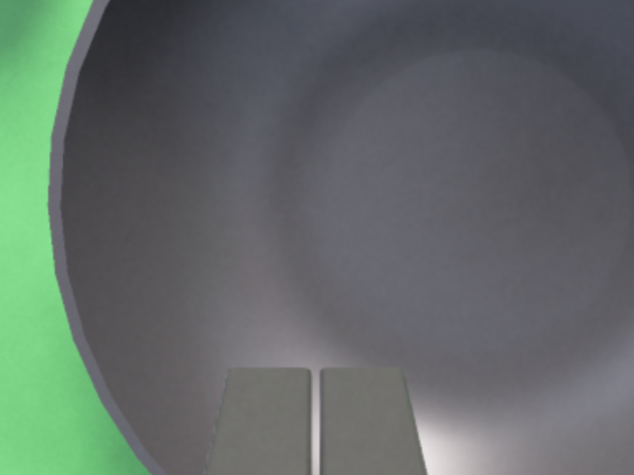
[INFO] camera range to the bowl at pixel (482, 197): 224 millimetres
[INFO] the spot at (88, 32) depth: 194 millimetres
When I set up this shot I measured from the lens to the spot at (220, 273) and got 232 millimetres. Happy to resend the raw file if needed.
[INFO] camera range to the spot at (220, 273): 232 millimetres
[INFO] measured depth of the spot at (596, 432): 220 millimetres
